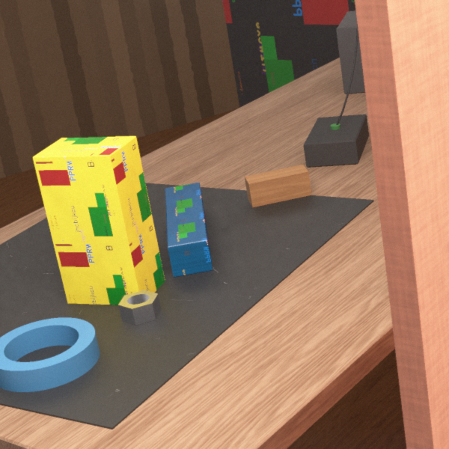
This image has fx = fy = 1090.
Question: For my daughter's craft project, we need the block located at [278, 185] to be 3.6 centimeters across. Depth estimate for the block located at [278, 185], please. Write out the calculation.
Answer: Actual size ≈ 4.2 cm
Opposite edges: (275, 170), (281, 200)
Size in pixels = √((281 - 275)² + (200 - 170)²) = 31 px
Distance = focal length × actual size / size in pixels = 1090 × 4.2 / 31 = 147.7 cm
